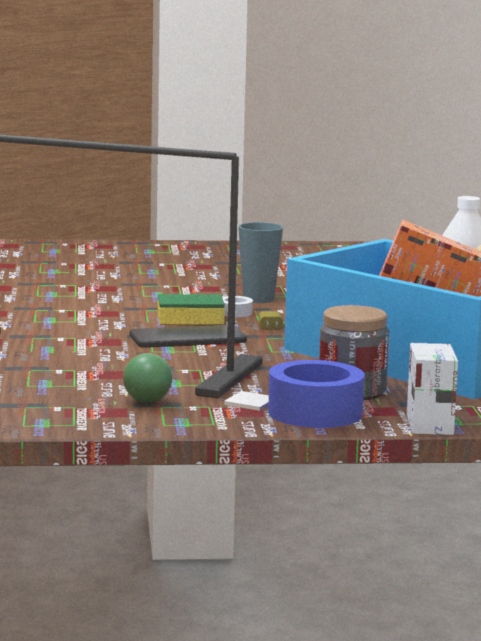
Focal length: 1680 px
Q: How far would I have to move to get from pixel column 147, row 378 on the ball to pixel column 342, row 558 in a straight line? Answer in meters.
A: Around 1.85 m.
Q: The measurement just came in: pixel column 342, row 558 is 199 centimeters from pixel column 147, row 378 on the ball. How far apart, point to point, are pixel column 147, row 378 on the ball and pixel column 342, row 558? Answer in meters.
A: Straight line: 1.99 m.
